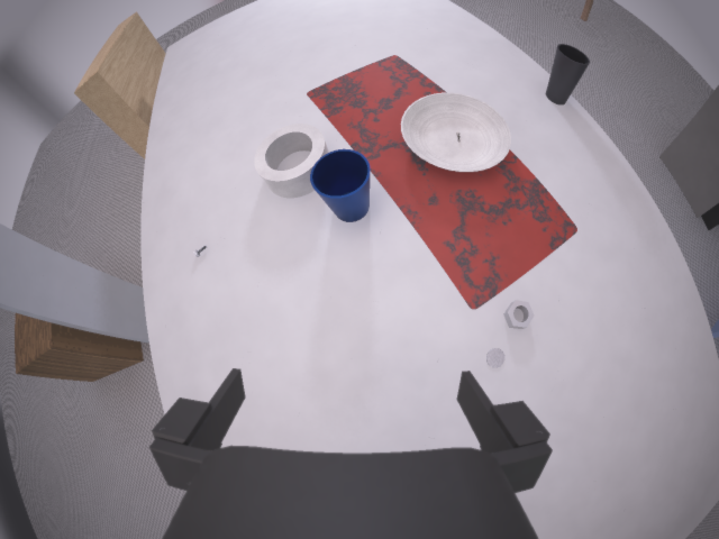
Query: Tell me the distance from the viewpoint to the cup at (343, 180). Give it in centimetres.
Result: Looks like 40.4 centimetres.
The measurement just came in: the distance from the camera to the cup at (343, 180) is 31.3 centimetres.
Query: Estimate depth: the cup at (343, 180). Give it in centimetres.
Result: 31.3 centimetres.
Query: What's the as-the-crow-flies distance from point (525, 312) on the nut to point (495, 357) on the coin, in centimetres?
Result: I get 5.3 centimetres.
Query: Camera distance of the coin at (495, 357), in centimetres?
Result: 25.7 centimetres from the camera.
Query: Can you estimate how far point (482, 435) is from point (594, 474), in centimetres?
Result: Straight line: 29.9 centimetres.
